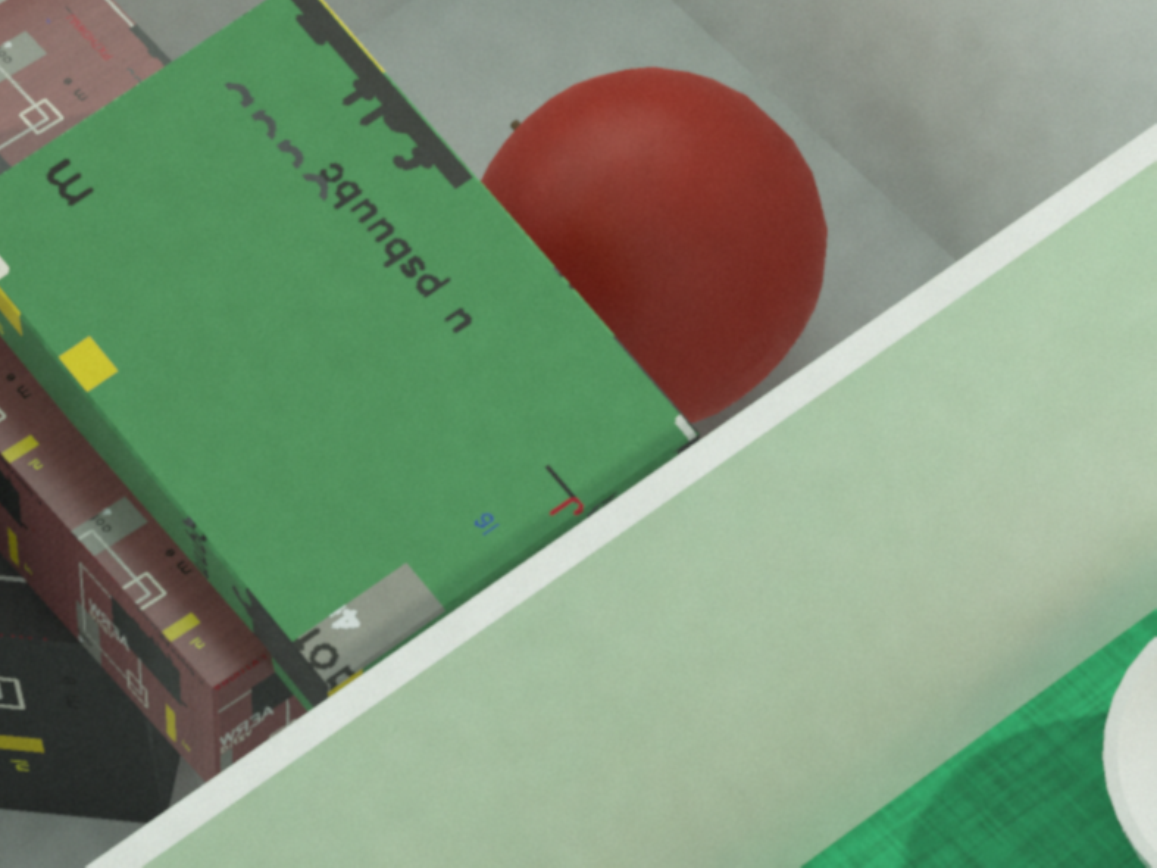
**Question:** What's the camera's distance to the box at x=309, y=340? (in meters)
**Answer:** About 1.34 metres

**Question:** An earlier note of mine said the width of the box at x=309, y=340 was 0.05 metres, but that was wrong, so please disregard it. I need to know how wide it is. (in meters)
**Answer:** About 0.1 metres

